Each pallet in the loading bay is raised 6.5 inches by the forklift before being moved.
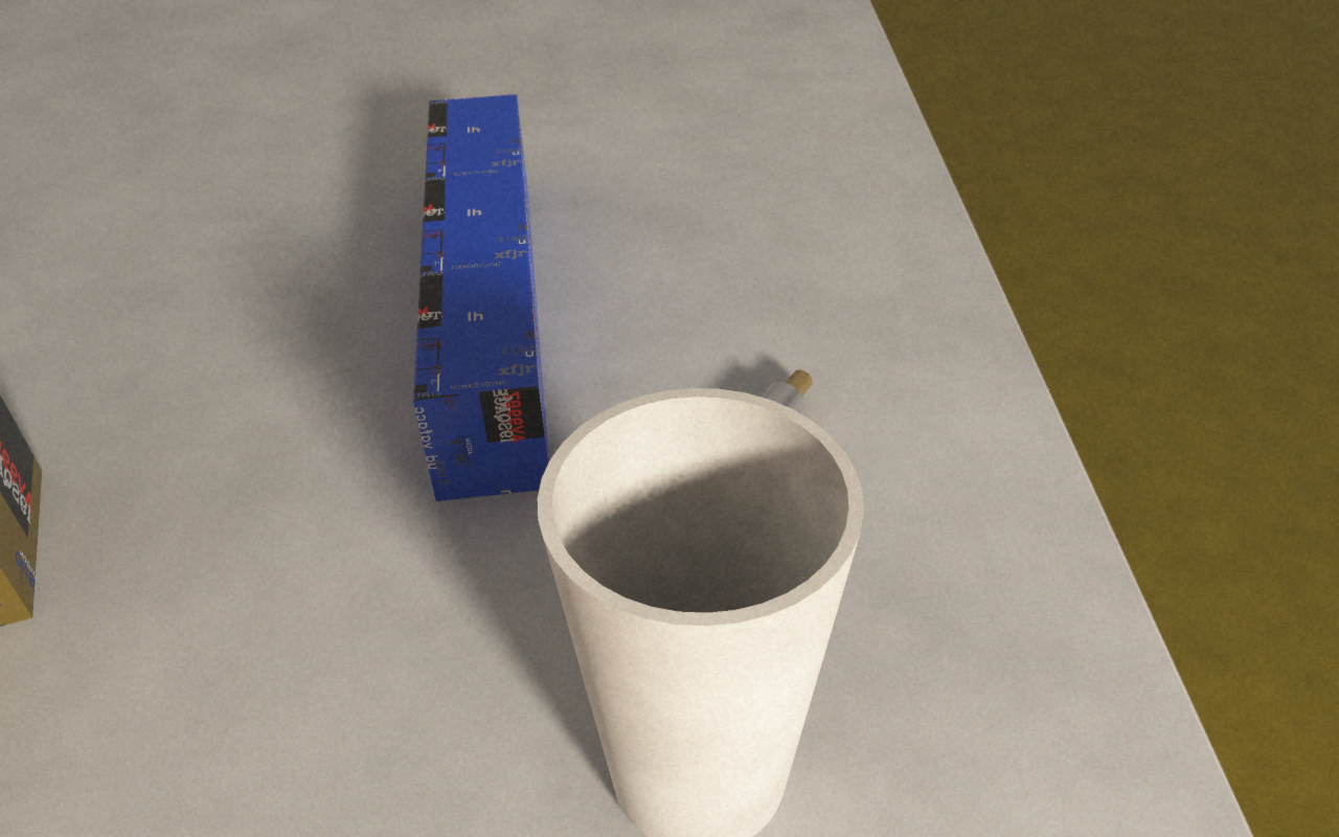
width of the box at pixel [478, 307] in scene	1.5 inches
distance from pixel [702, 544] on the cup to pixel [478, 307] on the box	5.6 inches
